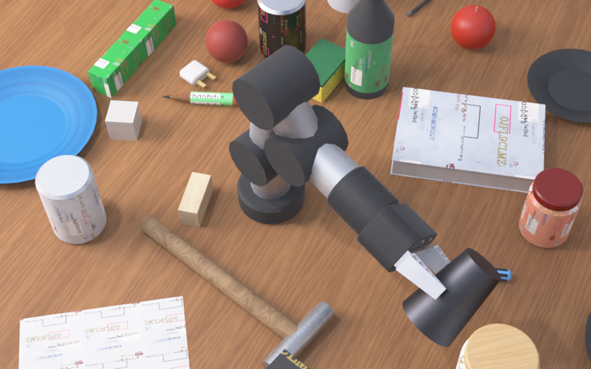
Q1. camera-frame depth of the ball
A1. 1.406 m.

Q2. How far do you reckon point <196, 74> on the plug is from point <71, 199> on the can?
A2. My estimate is 0.342 m.

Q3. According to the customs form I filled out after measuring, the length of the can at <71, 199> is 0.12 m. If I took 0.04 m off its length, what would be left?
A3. That would be 0.08 m.

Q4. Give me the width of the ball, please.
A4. 0.063 m

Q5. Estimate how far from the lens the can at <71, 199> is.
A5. Depth: 1.127 m.

